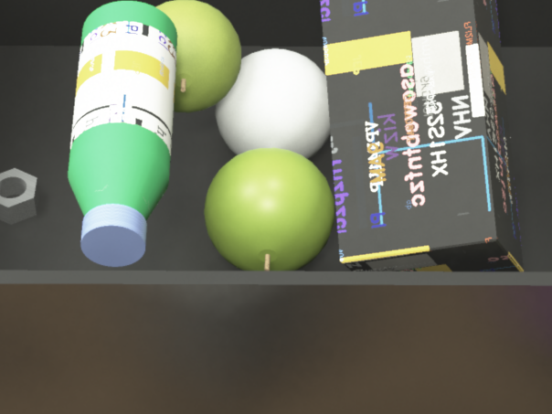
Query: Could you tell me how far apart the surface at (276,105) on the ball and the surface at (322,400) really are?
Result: Approximately 18.5 cm.
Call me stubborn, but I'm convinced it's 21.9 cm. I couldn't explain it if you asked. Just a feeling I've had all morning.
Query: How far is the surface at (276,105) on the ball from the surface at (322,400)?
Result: Approximately 18.5 cm.
